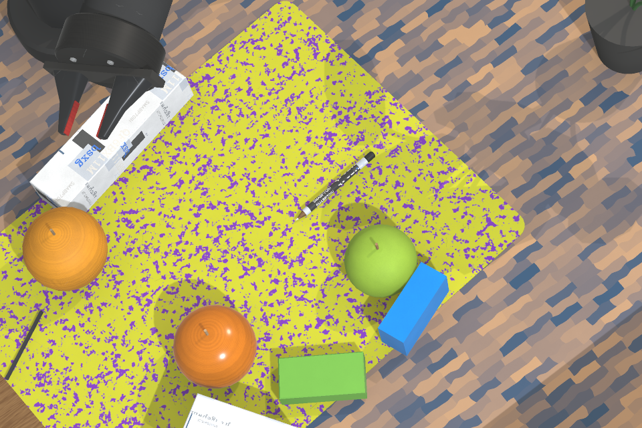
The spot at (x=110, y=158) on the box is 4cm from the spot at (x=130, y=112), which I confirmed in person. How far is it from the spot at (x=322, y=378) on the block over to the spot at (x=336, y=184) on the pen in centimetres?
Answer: 15cm
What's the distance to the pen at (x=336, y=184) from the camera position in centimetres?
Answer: 119cm
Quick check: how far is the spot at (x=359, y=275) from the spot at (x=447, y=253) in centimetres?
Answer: 8cm
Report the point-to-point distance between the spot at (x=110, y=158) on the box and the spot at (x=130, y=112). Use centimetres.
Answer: 4cm
